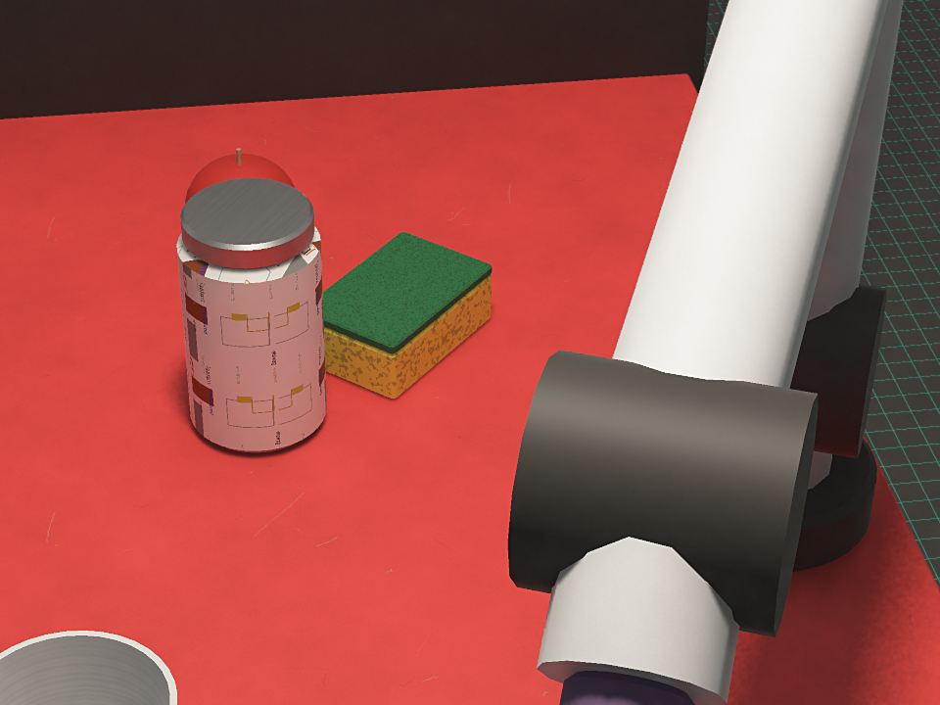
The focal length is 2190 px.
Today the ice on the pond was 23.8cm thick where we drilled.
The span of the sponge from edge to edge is 7.4cm.
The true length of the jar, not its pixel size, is 14.7cm.
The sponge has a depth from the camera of 122.8cm.
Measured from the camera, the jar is 112.6cm away.
